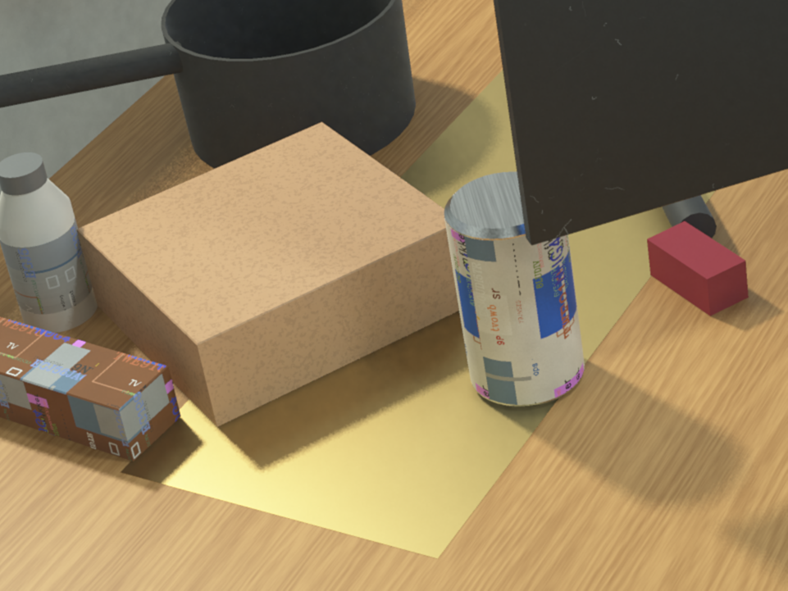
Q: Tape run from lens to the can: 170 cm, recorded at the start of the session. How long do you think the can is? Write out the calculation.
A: Distance from the camera ≈ 170.0 cm (given)
Edges: (497, 173), (535, 406)
Apparent size = √((535 - 497)² + (406 - 173)²) = 236 px
Focal length ≈ 2140 px
Actual size = distance from the camera × apparent size / focal length = 170.0 × 236 / 2140 = 18.7 cm
